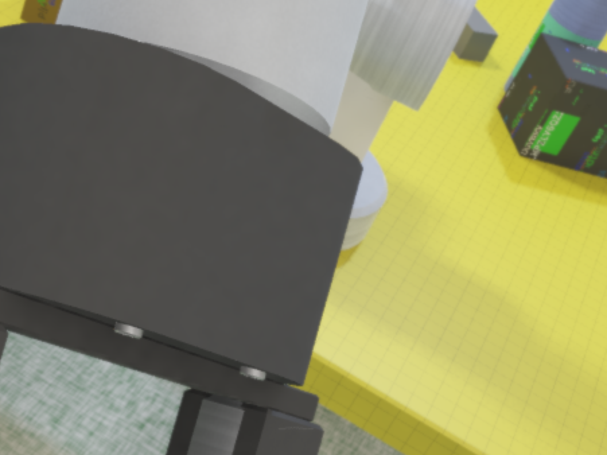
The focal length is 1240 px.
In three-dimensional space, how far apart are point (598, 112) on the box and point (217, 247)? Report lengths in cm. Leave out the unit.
77.7
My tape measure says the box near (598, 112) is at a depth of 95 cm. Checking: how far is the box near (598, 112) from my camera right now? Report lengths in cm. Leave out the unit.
95
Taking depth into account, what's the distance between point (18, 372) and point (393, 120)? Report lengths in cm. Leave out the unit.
87.9
